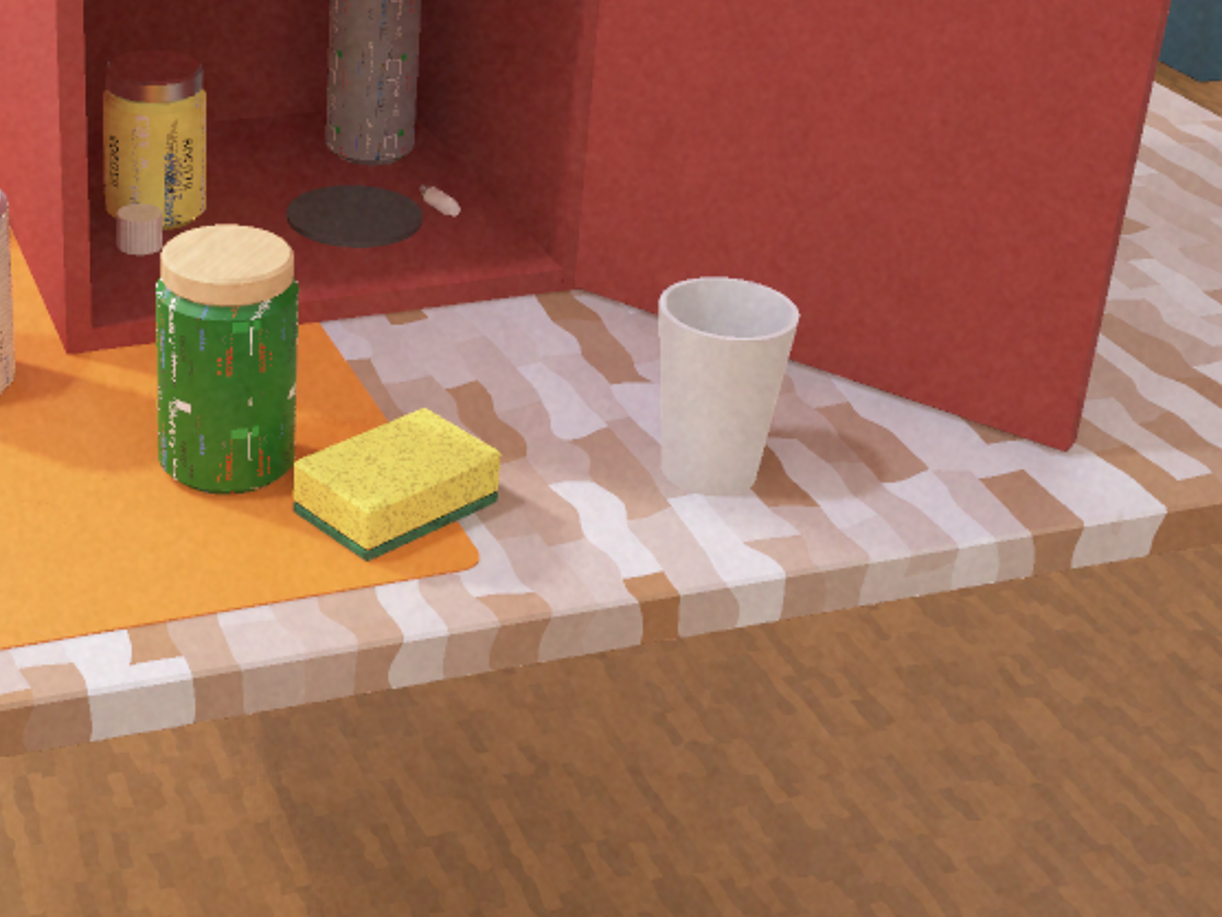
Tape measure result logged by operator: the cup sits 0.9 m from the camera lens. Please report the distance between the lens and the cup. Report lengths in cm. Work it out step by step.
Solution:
Depth = 90.0 cm (given)
So the depth is 90.0 cm.
